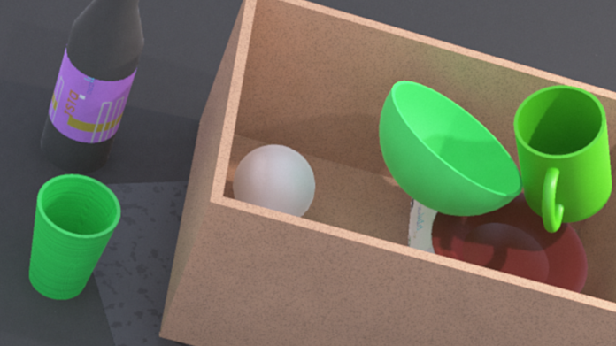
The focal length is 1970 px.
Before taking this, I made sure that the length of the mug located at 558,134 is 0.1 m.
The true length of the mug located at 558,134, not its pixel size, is 0.1 m.
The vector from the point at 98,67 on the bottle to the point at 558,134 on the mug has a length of 0.3 m.
